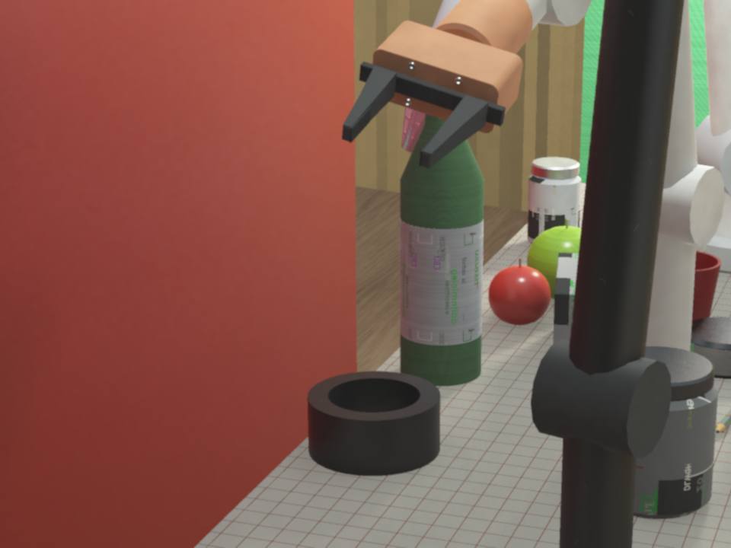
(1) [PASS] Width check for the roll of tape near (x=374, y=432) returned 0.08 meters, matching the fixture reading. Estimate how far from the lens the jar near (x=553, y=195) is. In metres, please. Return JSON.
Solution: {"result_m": 1.39}
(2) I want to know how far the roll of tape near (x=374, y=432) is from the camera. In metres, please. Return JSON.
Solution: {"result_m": 0.94}
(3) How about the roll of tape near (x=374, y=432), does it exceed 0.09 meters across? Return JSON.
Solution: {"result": false}
